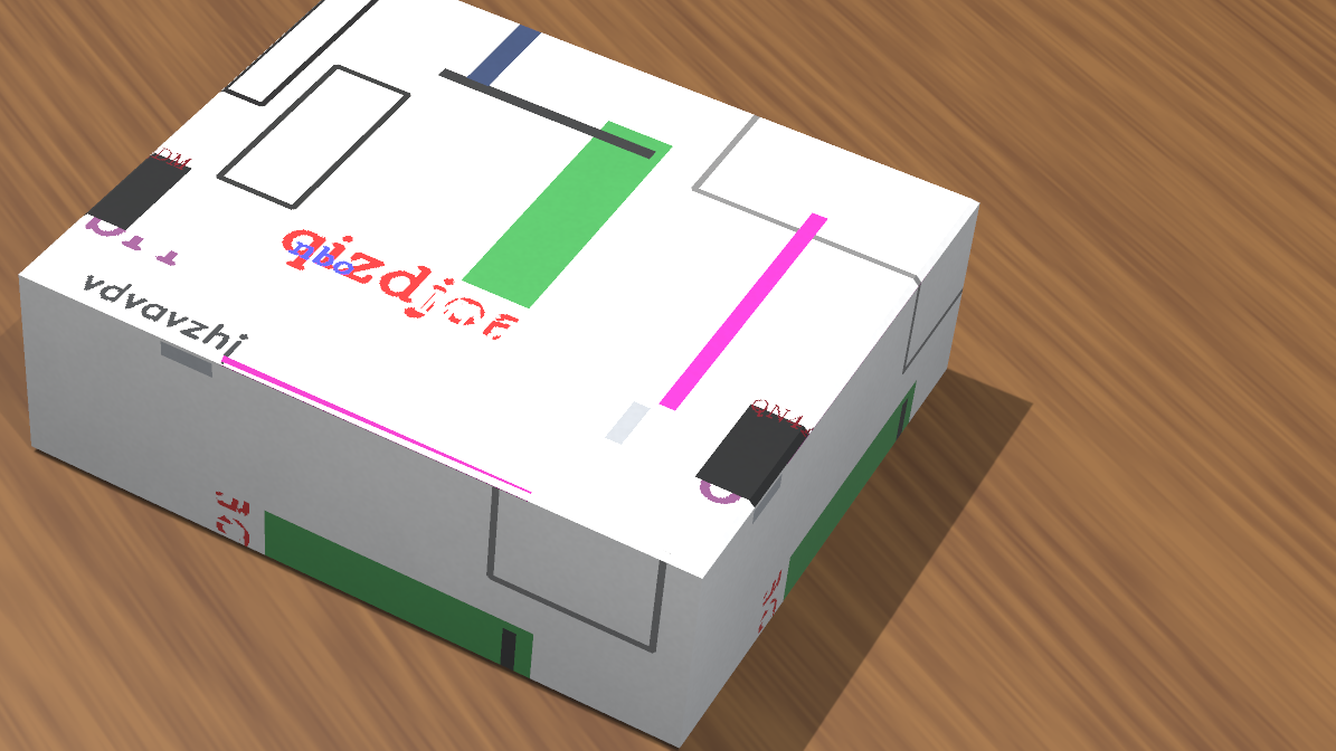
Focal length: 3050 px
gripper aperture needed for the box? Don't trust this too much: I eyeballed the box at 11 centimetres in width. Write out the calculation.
Distance from the camera ≈ 38.4 cm
Endpoints: (147, 157), (860, 489)
Apparent span = √((860 − 147)² + (489 − 157)²) = 787 px
Actual span = distance from the camera × apparent span ÷ focal length = 38.4 × 787 ÷ 3050 = 9.9 cm
